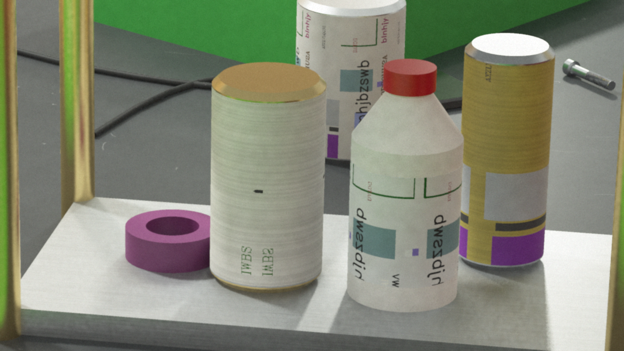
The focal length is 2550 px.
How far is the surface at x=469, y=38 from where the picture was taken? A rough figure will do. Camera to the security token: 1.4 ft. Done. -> Approximately 7 ft
